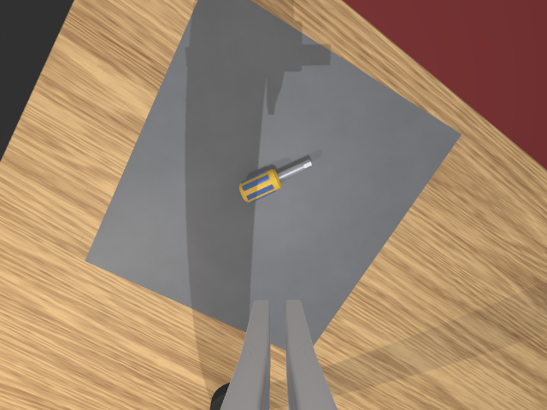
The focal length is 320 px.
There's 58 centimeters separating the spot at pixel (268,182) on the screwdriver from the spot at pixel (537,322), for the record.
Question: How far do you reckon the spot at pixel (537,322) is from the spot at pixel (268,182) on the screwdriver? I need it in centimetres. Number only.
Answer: 58

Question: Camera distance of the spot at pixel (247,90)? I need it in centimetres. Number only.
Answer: 47.2

